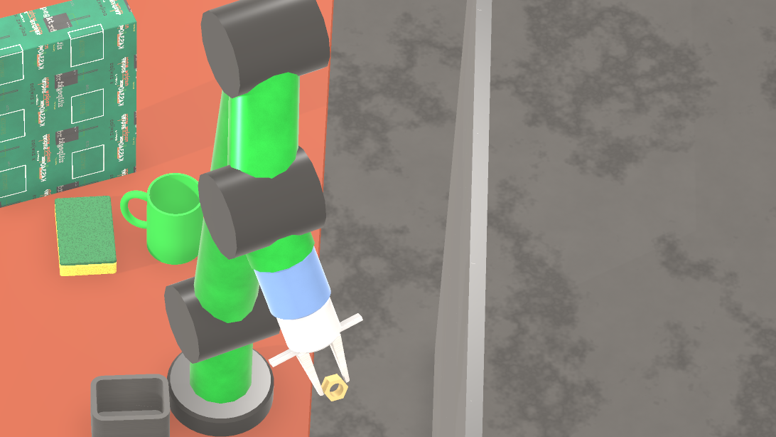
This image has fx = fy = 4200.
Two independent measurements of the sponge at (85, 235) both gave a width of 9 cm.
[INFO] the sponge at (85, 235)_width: 9 cm
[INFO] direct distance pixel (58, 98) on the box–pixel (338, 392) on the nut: 88 cm
